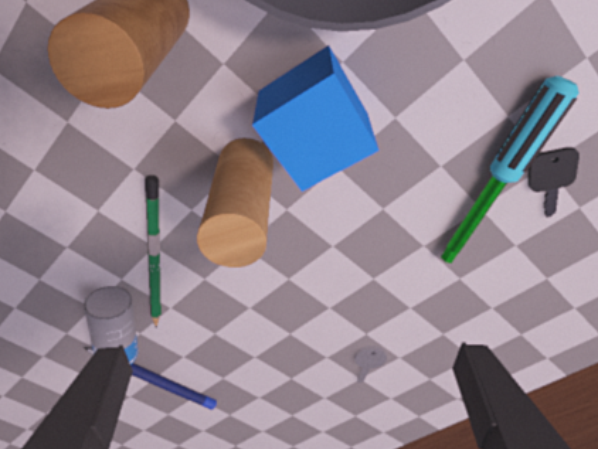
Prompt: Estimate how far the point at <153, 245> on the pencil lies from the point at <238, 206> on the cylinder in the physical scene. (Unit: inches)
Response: roughly 4.7 inches

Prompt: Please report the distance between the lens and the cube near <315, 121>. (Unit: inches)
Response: roughly 8.3 inches

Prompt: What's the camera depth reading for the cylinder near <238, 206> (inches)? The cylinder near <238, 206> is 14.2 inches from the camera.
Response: 14.2 inches

